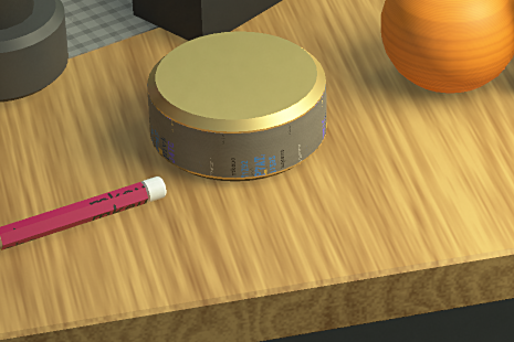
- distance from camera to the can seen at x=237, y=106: 1.02 m
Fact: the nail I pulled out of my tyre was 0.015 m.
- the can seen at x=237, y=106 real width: 0.08 m
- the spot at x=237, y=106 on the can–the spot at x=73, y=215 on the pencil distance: 0.09 m
